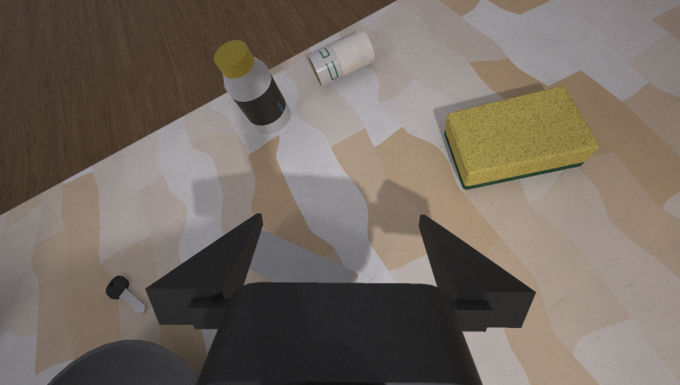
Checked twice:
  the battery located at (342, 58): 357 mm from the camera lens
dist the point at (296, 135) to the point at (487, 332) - 270 mm.
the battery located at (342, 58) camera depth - 357 mm.
